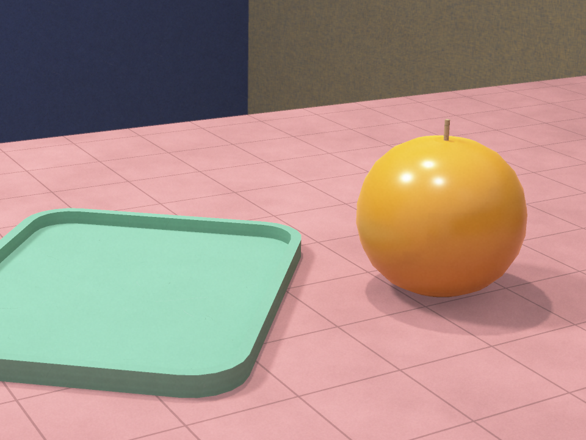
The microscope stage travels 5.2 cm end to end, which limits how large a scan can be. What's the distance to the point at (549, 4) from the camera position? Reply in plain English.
Looks like 312.1 cm.
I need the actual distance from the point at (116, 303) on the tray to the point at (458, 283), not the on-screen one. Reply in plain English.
About 16.2 cm.
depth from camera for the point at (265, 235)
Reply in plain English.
63.8 cm, roughly.
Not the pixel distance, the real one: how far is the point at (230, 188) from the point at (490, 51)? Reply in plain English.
I'd say 265.5 cm.
